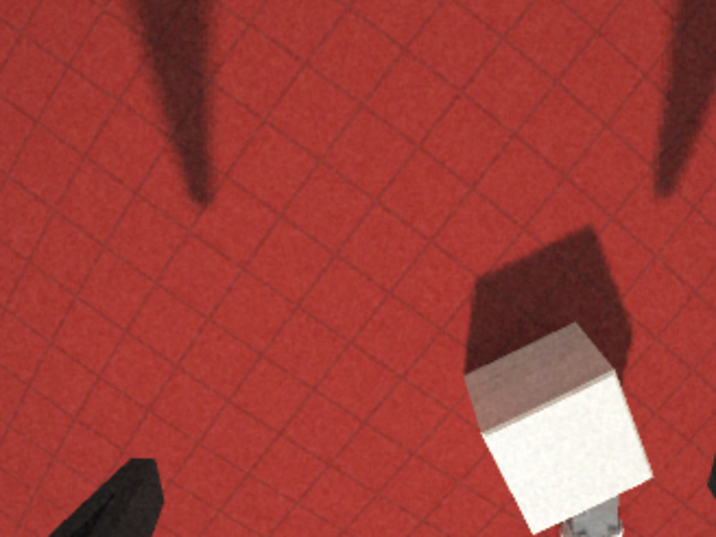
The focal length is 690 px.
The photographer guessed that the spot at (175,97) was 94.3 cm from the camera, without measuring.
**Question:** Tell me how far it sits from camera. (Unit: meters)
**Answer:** 0.138 m

